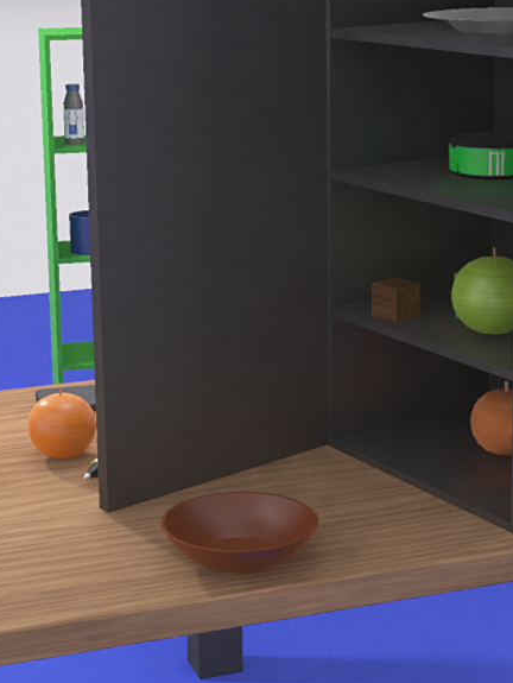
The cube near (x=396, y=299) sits 5.2 feet from the camera.
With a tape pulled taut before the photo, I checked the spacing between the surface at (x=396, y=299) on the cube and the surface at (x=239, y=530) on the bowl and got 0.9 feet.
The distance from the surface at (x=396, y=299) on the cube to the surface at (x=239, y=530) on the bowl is 0.9 feet.
